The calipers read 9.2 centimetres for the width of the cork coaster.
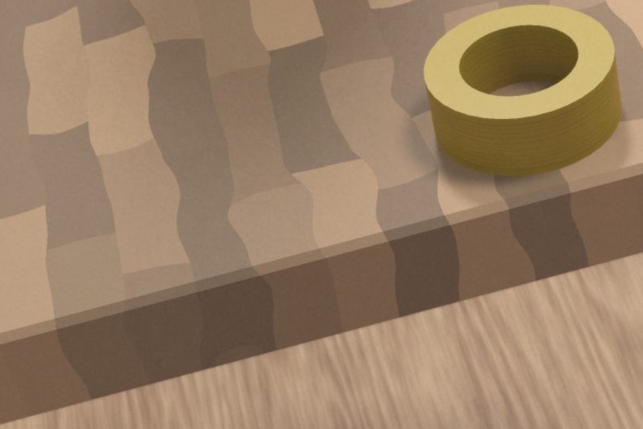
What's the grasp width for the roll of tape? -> 5 centimetres
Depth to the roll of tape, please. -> 56.4 centimetres
